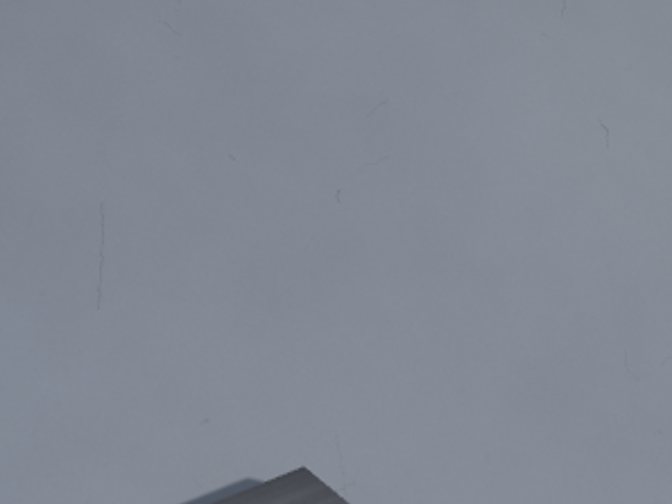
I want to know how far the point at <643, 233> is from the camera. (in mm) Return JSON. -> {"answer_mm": 220}
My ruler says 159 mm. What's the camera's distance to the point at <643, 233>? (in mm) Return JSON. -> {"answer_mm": 159}
